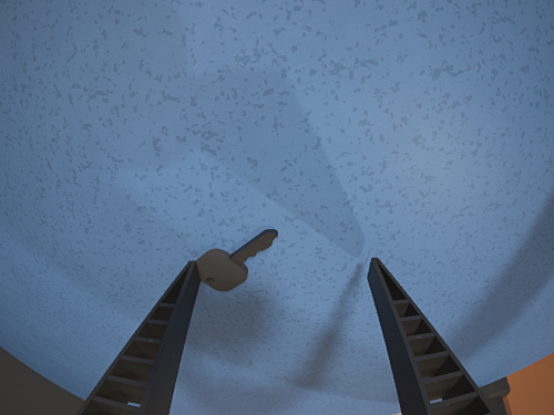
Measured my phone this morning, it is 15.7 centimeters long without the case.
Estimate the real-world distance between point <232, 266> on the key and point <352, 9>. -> 10.6 centimeters.
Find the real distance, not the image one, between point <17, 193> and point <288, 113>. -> 14.1 centimeters.
